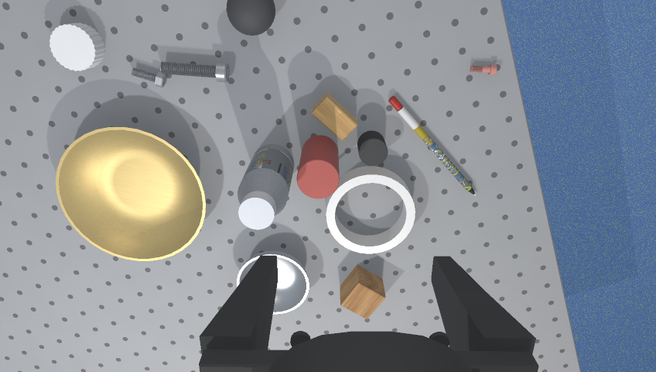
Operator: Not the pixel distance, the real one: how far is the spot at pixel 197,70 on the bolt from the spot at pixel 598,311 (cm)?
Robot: Roughly 183.4 centimeters
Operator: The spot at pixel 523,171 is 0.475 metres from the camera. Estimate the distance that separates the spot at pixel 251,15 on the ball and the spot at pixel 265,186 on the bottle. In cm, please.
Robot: Roughly 14.5 centimeters
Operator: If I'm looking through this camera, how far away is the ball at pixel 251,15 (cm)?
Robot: Roughly 37.4 centimeters
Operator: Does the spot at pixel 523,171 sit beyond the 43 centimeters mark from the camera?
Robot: Yes
